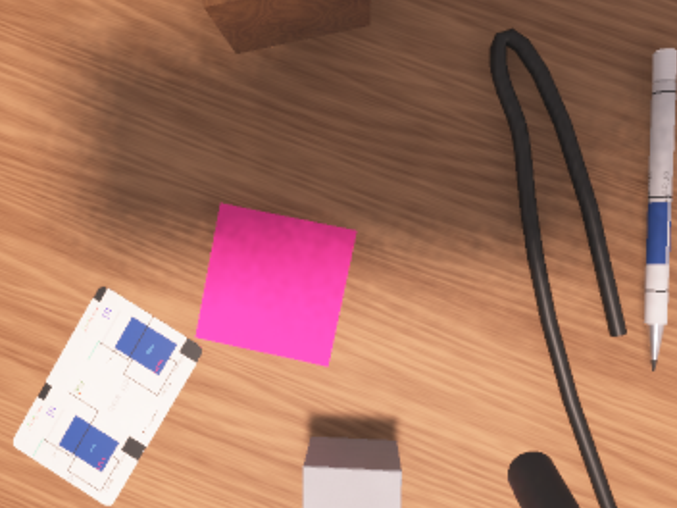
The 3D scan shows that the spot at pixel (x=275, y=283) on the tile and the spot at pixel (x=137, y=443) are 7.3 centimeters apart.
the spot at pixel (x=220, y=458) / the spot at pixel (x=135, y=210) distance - 8.8 centimeters.
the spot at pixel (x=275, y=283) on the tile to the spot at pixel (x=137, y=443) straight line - 7.3 centimeters.
